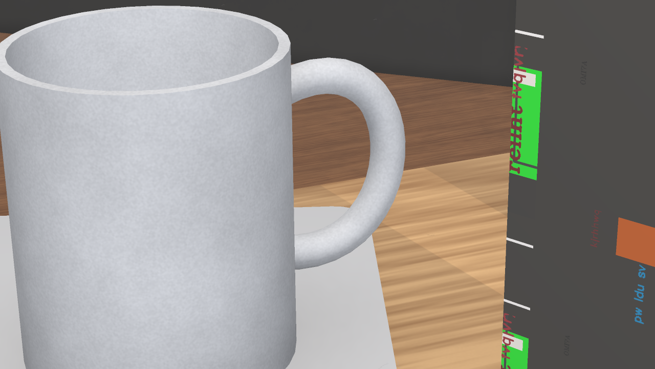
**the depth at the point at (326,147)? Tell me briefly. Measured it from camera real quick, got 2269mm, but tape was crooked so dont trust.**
Maybe 2586mm.

